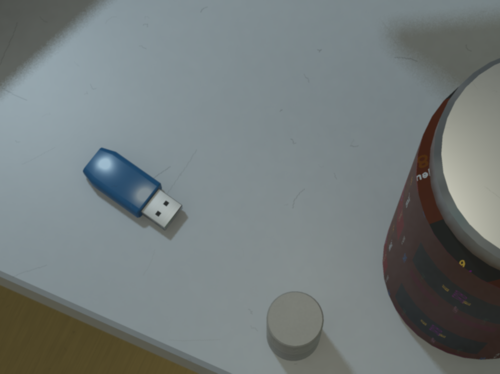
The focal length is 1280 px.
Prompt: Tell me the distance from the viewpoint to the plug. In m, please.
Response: 0.51 meters

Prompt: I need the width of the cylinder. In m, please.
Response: 0.02 meters

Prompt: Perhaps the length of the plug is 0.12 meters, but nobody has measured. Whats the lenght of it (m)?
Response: 0.04 meters

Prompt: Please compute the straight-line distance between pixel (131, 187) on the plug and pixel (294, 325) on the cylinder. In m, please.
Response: 0.09 meters

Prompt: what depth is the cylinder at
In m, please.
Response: 0.47 meters

